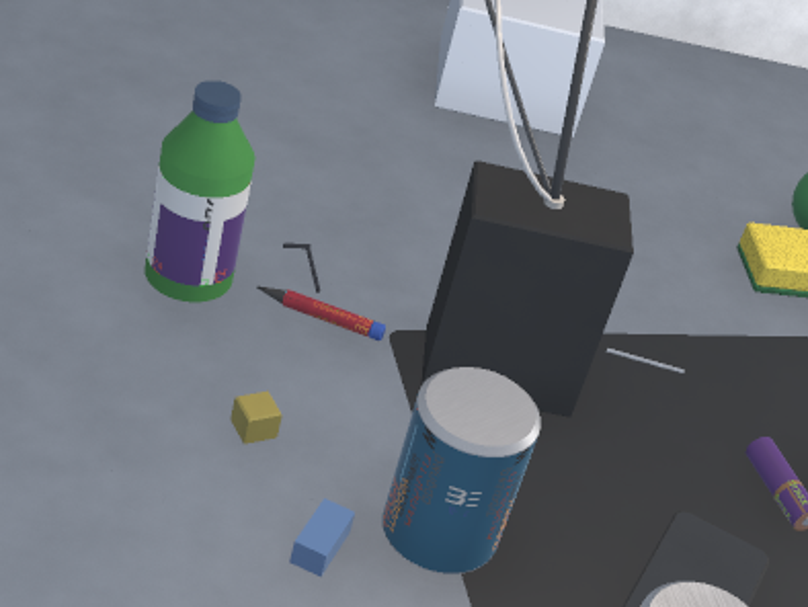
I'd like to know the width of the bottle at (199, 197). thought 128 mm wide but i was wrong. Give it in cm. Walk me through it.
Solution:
Depth ~ 104.9 cm
Opposite edges: (155, 183), (246, 198)
Size in the image = sqrt((246 - 155)**2 + (198 - 183)**2) = 92 px
Focal length ~ 1580 px
Physical size = depth * size in the image / focal length = 104.9 * 92 / 1580 = 6.1 cm
